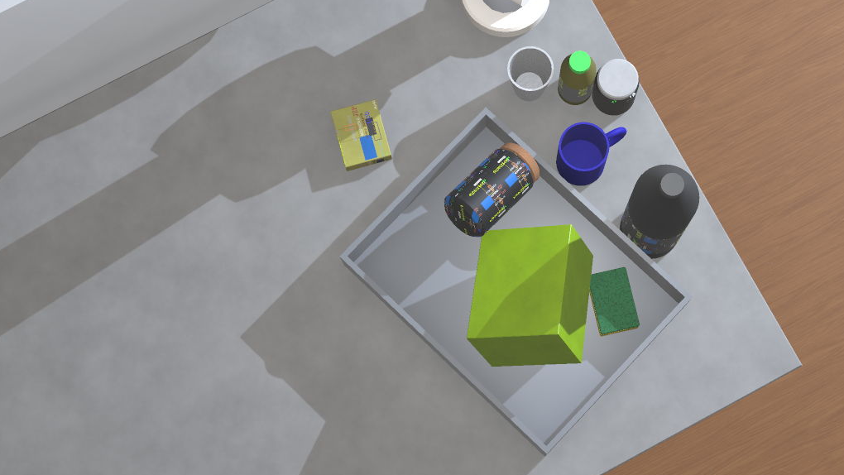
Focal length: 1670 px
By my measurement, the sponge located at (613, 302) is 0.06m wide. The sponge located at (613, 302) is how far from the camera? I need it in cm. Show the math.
True size = 6.0 cm, as given
Edge pixels: (592, 306), (632, 297)
Size in the image = sqrt((632 - 592)^2 + (306 - 297)^2) = 41 px
Depth = focal length * true size / size in the image = 1670 * 6.0 / 41 = 244.4 cm
